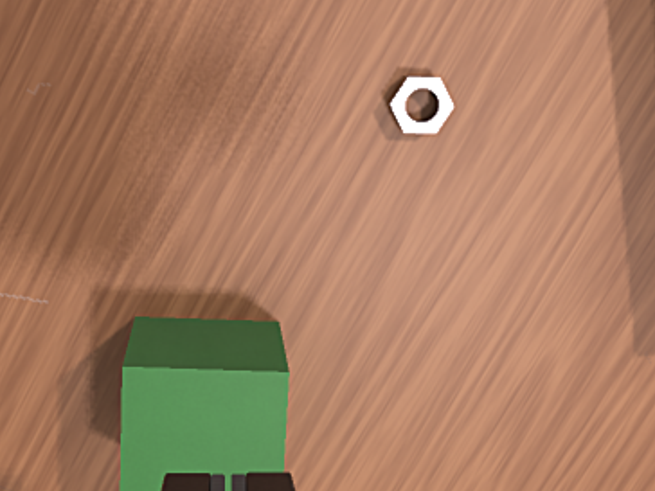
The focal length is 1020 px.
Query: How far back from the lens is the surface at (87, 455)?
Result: It's 10.2 inches away.
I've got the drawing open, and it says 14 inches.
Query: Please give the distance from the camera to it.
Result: The depth is 14 inches.
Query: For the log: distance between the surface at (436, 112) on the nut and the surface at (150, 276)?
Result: I get 4.3 inches.
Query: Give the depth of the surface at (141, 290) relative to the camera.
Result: The depth is 13.5 inches.
